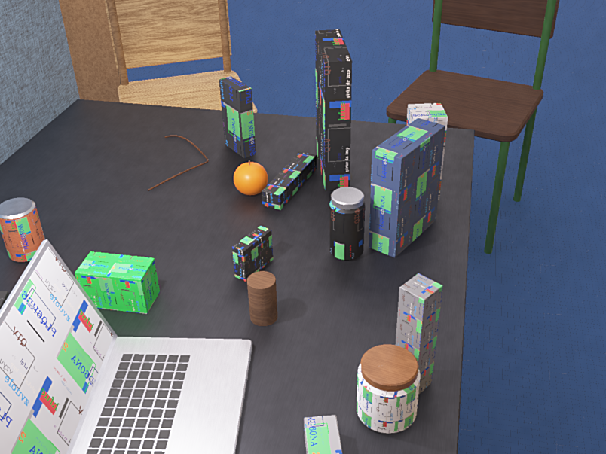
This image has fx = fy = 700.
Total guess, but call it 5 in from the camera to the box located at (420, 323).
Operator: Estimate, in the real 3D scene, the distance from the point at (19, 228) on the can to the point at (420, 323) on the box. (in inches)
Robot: Approximately 31.4 in
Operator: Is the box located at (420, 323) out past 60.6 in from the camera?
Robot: No
